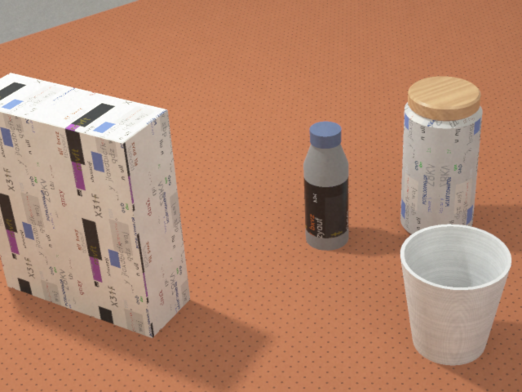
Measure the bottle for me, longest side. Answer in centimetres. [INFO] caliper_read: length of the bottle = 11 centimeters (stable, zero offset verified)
11
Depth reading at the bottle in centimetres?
74.1
